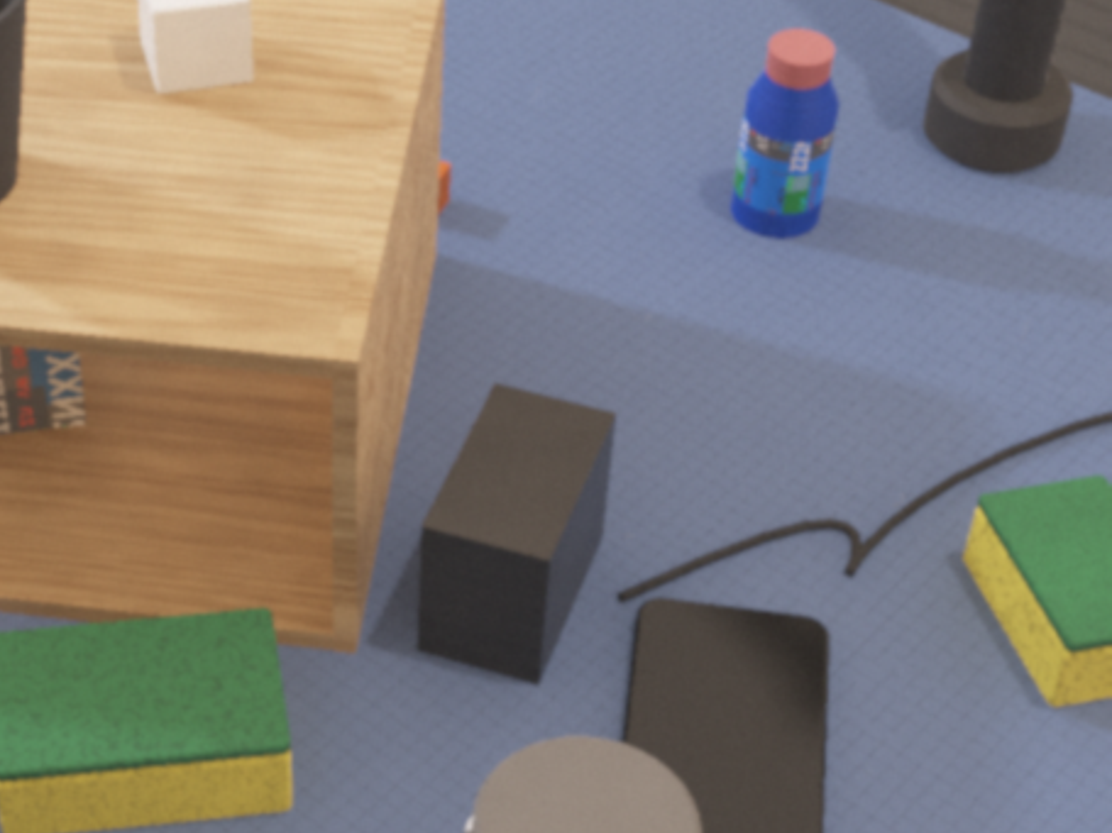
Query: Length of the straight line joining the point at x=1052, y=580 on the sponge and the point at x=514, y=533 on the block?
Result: Approximately 216 mm.
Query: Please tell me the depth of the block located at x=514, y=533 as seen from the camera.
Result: Close to 883 mm.
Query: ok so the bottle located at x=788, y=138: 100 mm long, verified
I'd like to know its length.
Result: 100 mm.
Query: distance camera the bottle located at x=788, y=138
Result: The depth is 1070 mm.
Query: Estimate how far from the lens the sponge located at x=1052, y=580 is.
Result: 895 mm.
